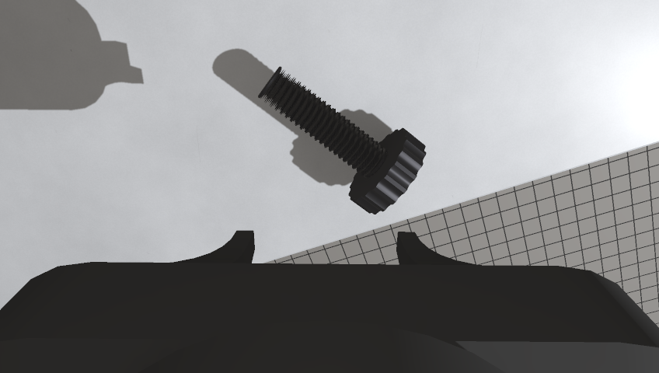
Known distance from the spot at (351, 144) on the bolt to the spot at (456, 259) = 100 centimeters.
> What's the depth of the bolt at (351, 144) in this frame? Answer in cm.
22.5 centimeters
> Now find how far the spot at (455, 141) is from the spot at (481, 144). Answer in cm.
1.5 centimeters
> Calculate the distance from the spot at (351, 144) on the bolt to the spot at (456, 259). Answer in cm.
100 centimeters
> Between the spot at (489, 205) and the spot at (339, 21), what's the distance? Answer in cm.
95.1 centimeters
